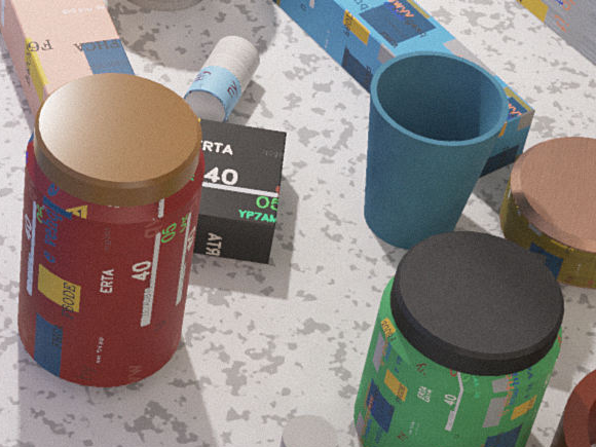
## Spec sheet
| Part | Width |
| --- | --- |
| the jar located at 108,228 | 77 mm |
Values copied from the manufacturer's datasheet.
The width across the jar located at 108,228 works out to 77 mm.
